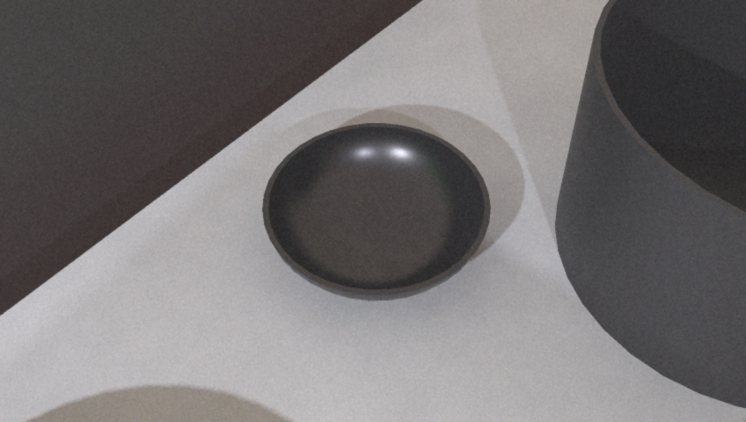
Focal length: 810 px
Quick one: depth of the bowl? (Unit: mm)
About 436 millimetres
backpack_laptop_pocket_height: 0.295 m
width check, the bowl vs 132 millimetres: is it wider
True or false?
False
